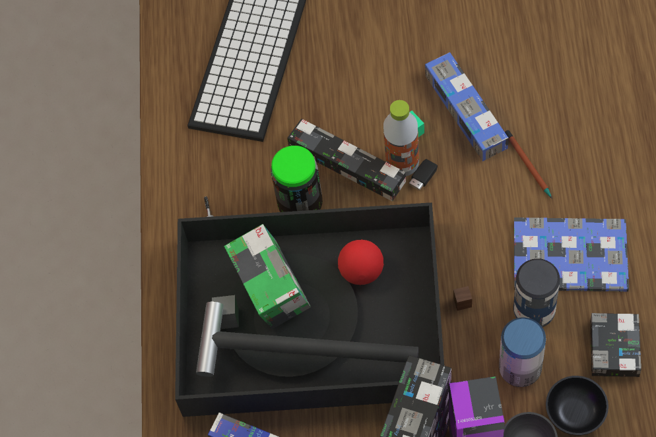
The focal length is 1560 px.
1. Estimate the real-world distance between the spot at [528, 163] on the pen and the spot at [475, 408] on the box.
0.53 m
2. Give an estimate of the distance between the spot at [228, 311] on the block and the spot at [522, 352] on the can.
About 0.46 m apart.
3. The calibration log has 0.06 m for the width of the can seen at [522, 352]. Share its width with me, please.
0.06 m
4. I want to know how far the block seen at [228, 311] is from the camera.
Depth: 2.25 m.
